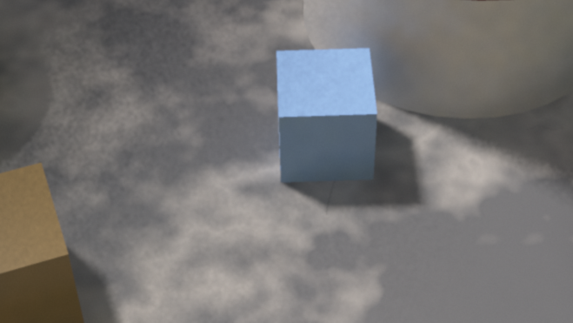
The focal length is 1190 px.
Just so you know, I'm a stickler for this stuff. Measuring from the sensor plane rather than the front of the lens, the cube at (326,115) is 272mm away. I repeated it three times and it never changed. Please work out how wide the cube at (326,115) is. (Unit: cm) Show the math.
Distance from the camera = 27.2 cm (your figure)
Edges: (278, 116), (376, 113)
Span in the image = sqrt((376 - 278)^2 + (116 - 113)^2) = 98 px
Actual span = distance from the camera * span in the image / focal length = 27.2 * 98 / 1190 = 2.2 cm
